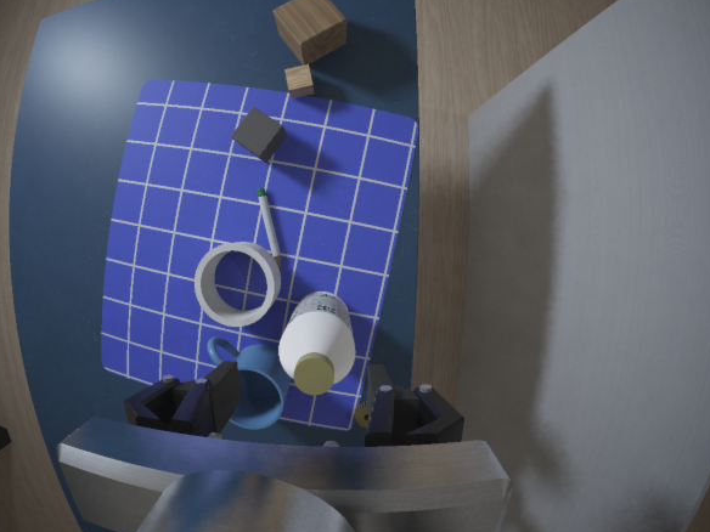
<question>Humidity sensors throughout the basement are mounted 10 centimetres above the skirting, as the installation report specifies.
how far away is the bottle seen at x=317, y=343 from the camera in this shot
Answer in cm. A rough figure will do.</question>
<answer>28 centimetres</answer>
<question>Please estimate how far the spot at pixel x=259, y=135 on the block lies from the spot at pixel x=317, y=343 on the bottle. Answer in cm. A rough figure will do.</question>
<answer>23 centimetres</answer>
